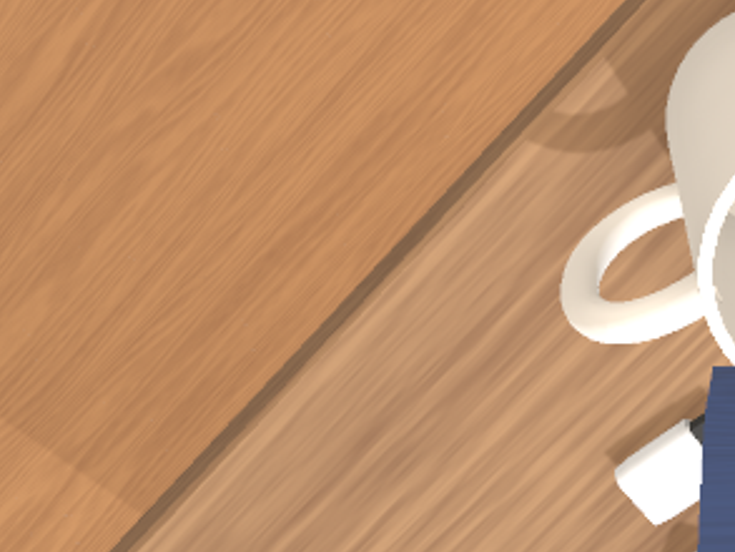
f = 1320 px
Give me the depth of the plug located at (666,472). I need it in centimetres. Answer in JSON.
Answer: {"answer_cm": 41.1}
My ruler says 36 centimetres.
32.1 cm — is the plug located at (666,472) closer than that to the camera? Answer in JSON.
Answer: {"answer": false}
